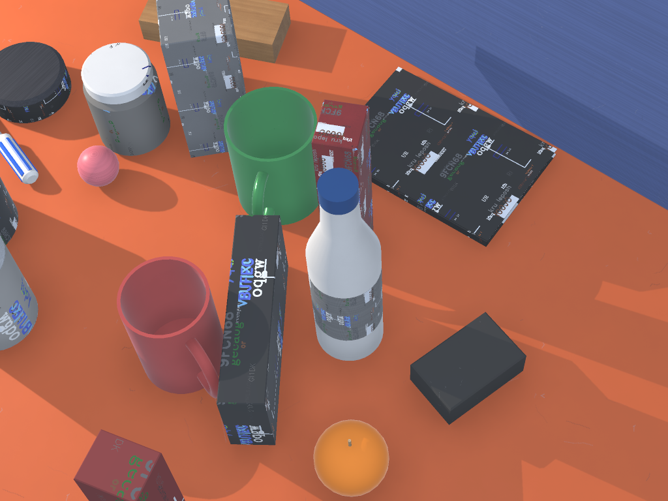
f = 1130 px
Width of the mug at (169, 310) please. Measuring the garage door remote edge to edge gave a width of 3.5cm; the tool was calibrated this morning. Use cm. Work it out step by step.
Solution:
Distance from the camera ≈ 92.7 cm
Endpoints: (132, 343), (218, 318)
Span in the image = √((218 − 132)² + (343 − 318)²) = 90 px
Real span = distance from the camera × span in the image ÷ focal length = 92.7 × 90 ÷ 1130 = 7.4 cm
